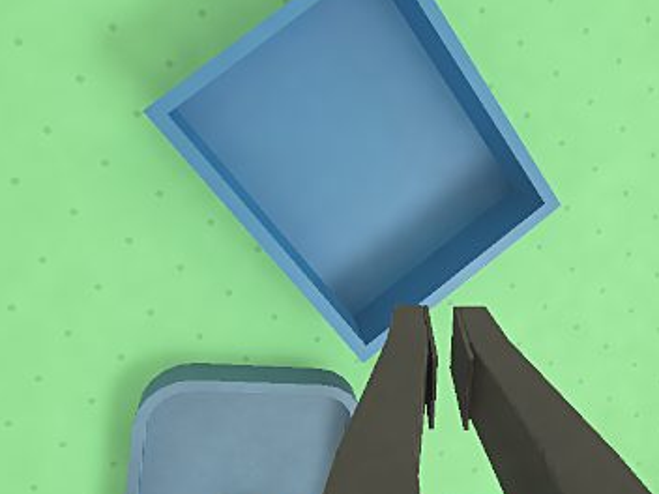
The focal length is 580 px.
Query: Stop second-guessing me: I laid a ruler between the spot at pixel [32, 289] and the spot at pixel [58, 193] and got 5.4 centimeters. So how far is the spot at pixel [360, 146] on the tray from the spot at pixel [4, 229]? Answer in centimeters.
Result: 18.9 centimeters.
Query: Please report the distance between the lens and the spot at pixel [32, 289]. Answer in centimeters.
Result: 32.6 centimeters.
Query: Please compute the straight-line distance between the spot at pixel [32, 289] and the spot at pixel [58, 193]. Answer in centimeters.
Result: 5.4 centimeters.
